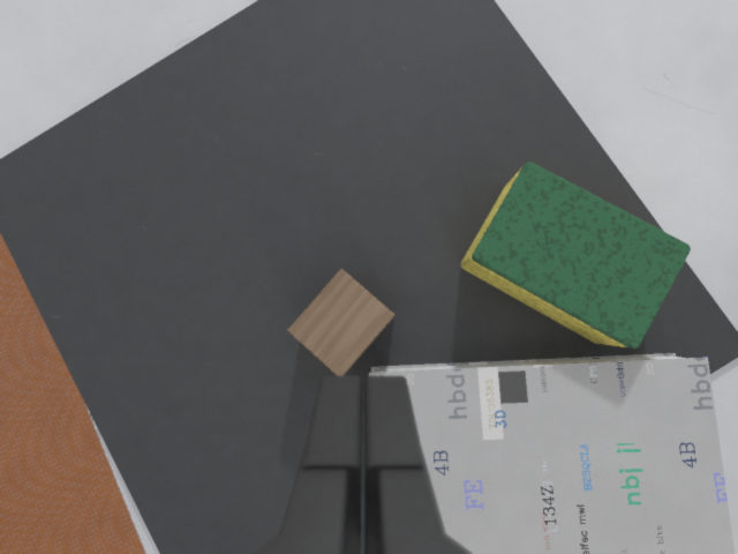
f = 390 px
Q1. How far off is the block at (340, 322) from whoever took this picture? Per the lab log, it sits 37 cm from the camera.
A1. 37 cm

